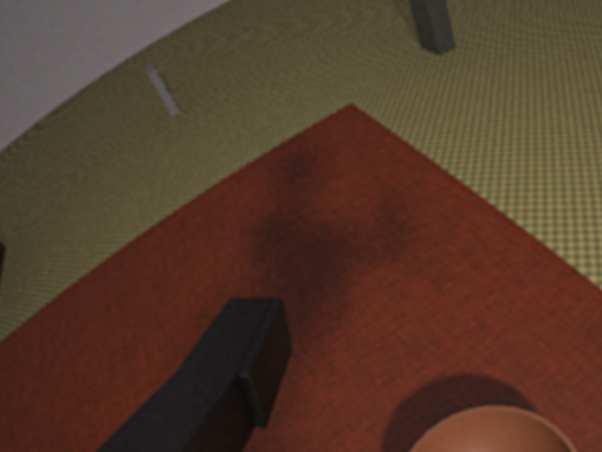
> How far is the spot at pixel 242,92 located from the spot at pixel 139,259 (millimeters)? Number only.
1934
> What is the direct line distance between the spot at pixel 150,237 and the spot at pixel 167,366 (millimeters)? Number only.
227
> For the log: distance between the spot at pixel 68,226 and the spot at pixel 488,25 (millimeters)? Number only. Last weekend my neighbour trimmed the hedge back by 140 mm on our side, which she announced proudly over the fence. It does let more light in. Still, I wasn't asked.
2245
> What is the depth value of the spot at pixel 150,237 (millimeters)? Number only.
651
